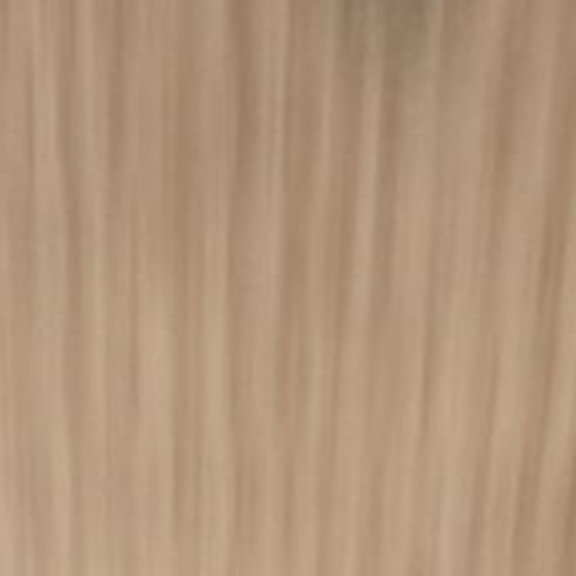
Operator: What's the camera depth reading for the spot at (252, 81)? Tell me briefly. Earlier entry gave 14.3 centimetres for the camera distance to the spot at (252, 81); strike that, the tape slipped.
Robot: 13.9 centimetres or so.
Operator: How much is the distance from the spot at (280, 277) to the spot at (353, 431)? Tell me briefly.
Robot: Around 2.4 centimetres.
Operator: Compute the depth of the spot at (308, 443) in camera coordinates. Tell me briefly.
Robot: Around 14.4 centimetres.
